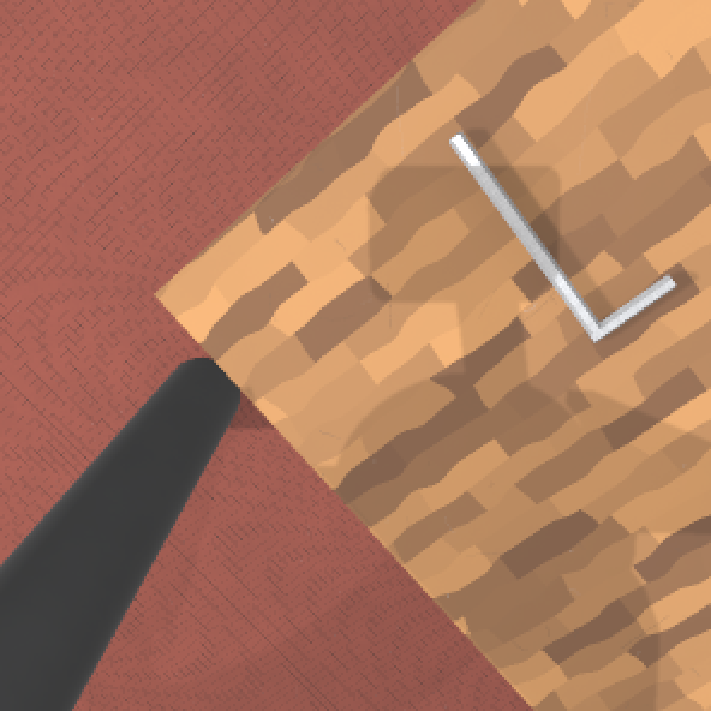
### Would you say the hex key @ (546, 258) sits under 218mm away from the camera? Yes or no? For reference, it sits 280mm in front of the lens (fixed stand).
No

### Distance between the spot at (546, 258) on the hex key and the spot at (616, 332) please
~39mm

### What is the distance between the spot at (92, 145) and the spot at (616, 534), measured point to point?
~782mm

